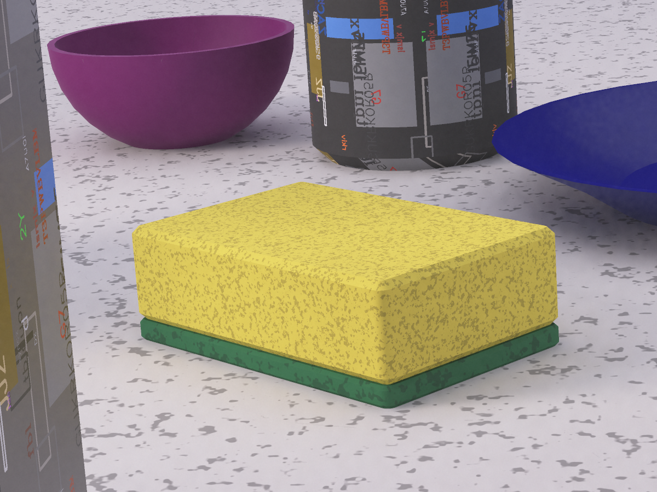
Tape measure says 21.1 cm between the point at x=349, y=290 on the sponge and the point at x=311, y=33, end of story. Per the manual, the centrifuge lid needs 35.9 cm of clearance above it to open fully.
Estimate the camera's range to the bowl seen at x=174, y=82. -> 60 cm
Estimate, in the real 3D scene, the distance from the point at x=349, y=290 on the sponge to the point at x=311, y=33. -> 21.1 cm
